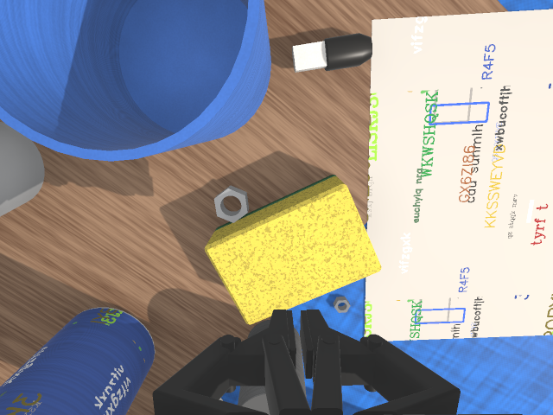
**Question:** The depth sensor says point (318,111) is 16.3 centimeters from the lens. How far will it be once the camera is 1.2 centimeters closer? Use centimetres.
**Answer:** 15.1

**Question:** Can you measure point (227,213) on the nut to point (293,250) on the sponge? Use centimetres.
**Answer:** 4.4

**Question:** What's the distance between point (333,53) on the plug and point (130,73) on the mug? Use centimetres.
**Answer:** 9.9

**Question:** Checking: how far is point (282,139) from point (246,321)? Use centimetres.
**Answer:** 9.6

